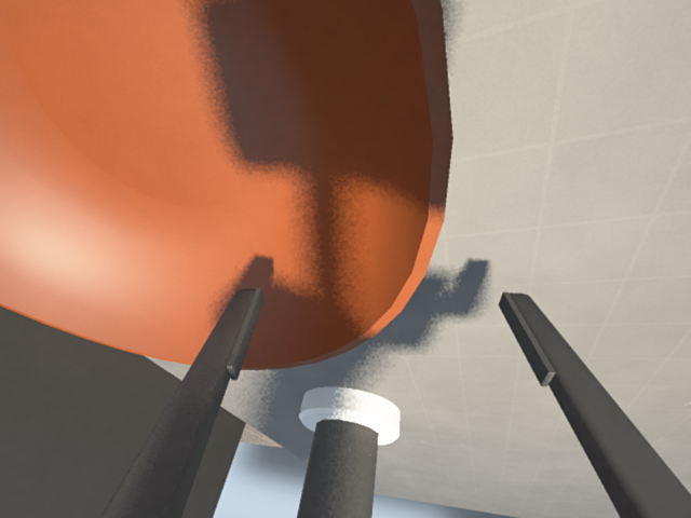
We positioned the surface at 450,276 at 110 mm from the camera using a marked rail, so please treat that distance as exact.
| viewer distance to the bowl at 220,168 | 89 mm |
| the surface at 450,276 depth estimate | 110 mm |
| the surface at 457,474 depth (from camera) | 325 mm |
